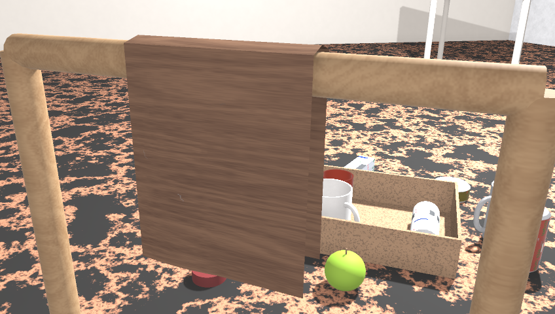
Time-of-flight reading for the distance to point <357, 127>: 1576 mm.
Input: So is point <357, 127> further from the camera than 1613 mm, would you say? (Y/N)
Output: N
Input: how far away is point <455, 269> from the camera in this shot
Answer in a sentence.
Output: That's 744 mm.
